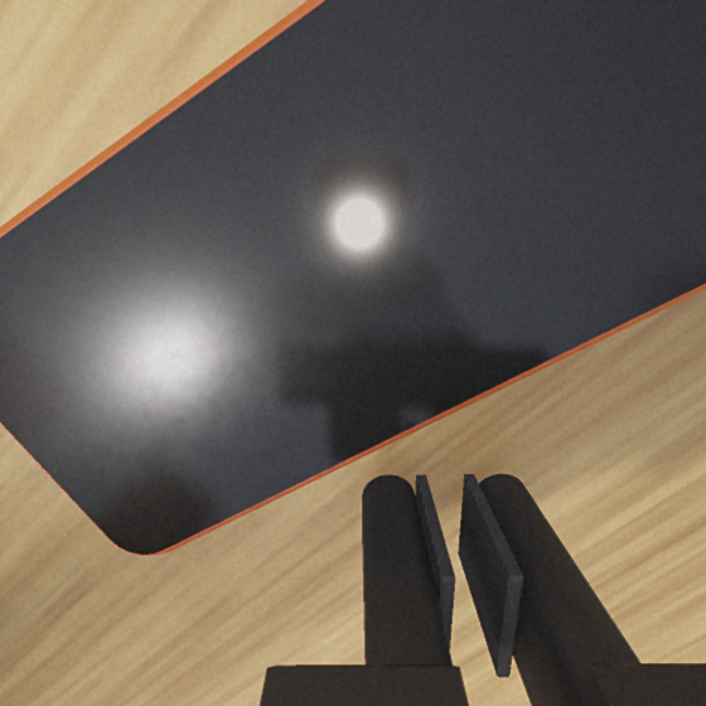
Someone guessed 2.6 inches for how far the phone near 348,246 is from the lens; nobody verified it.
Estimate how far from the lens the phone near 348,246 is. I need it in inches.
2.7 inches from the camera.
